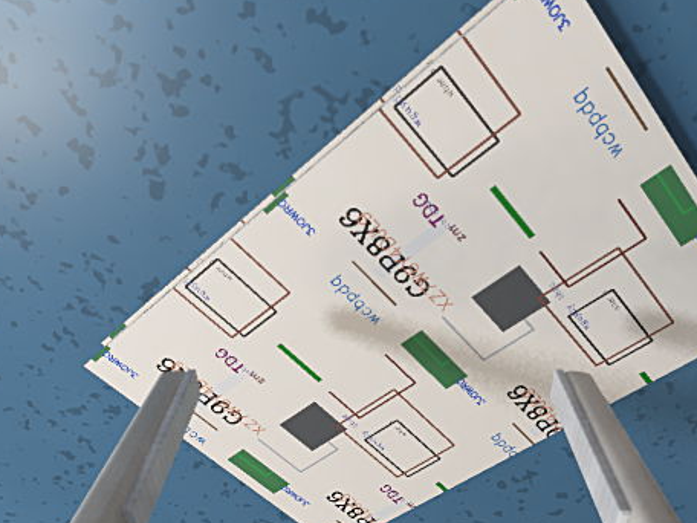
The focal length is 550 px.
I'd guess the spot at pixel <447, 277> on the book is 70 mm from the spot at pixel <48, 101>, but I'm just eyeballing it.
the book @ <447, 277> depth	172 mm.
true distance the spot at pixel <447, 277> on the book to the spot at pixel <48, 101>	132 mm.
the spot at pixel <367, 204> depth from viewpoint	162 mm.
